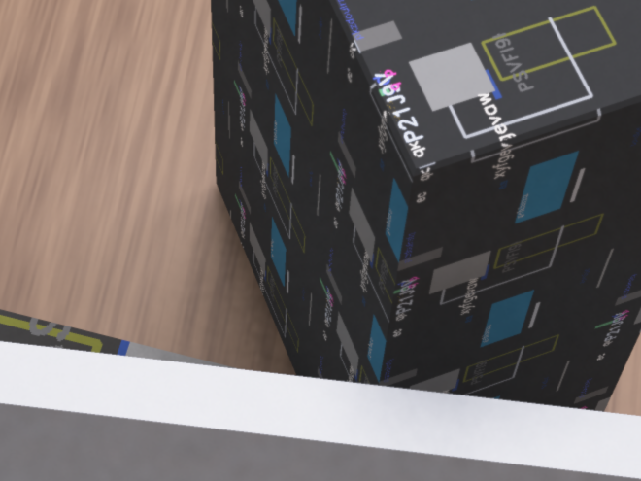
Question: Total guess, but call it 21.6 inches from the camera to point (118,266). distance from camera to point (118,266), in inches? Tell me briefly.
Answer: Point (118,266) is at a depth of 18.4 inches.

